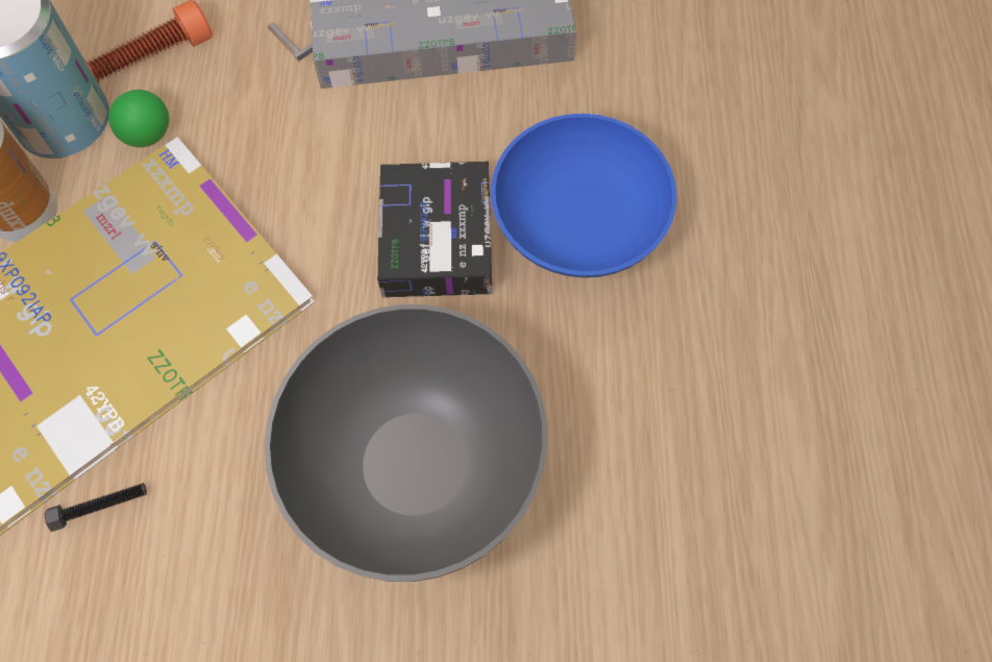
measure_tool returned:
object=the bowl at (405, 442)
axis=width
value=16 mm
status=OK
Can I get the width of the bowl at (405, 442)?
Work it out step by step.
16 mm can't be right, so I'll go by the picture.
Distance ~ 60.5 cm
Endpoints: (265, 443), (547, 443)
Size in pixels = 547 - 265 = 282 px
Focal length ~ 1090 px
Actual size = distance * size in pixels / focal length = 60.5 * 282 / 1090 = 15.7 cm
